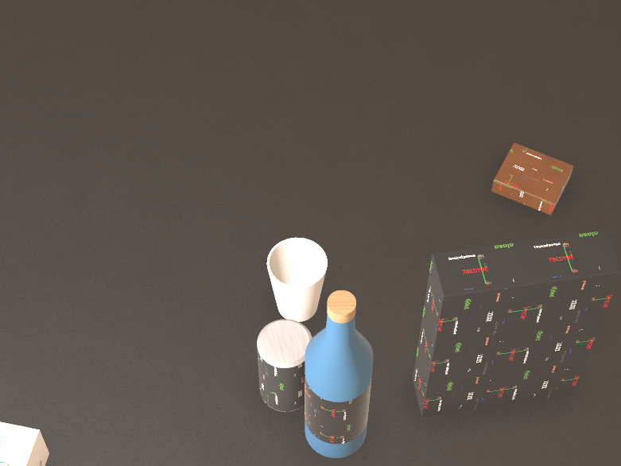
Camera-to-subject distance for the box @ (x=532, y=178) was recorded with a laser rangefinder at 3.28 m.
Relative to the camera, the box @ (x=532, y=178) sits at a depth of 3.28 m.
